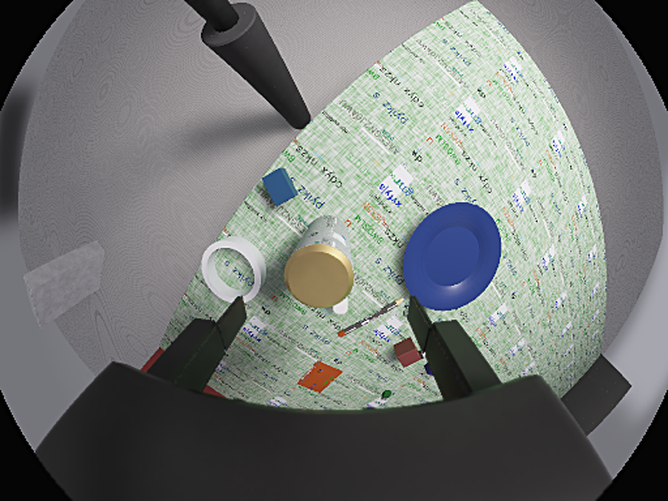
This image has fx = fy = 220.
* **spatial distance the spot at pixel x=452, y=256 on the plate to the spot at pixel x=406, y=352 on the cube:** 6 in
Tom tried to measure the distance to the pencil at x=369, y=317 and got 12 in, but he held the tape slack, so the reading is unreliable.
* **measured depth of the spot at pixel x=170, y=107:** 30 in
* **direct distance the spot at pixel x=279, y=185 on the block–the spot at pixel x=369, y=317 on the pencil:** 9 in
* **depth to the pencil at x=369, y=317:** 13 in
